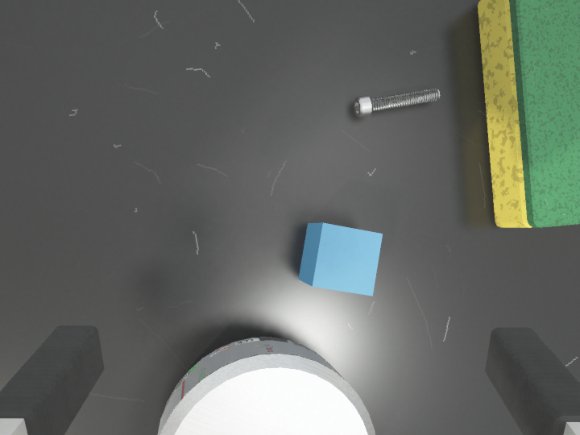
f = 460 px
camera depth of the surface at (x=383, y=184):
21.5 cm
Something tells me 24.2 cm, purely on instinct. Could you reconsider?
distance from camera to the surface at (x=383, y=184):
21.5 cm
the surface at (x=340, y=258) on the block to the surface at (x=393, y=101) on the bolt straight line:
7.8 cm
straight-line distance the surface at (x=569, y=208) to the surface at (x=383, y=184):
8 cm
